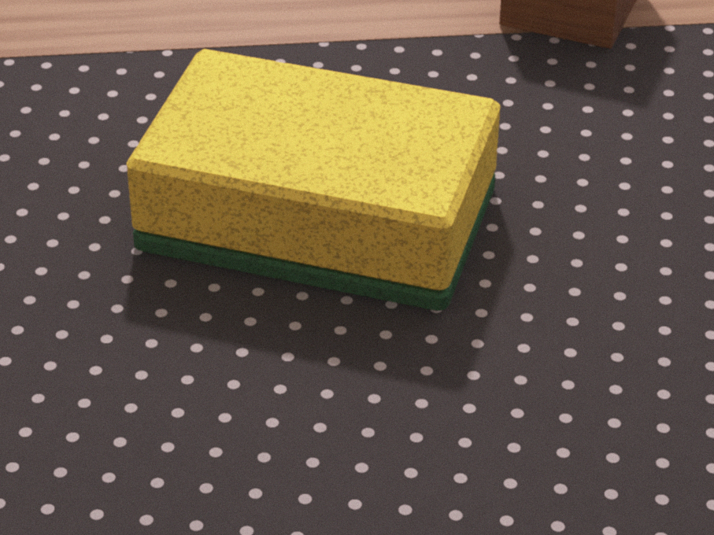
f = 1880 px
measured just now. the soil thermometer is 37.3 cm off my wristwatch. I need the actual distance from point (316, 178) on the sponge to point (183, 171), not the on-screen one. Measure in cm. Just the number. 3.3
